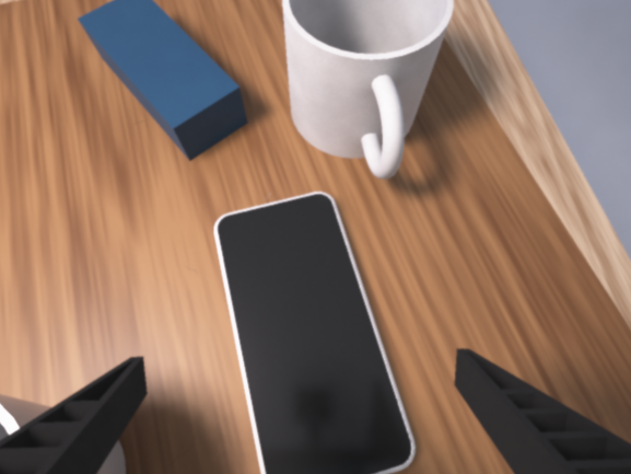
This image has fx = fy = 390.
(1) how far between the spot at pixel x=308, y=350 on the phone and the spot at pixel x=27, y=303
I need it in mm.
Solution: approximately 155 millimeters
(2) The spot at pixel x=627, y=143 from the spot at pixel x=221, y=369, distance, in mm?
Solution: approximately 1309 millimeters
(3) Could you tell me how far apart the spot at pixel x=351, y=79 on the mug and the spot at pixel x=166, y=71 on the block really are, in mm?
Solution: approximately 116 millimeters
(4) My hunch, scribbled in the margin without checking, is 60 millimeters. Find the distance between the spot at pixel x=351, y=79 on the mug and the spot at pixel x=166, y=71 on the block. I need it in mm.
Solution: approximately 116 millimeters
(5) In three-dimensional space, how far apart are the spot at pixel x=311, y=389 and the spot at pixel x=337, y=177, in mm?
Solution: approximately 123 millimeters
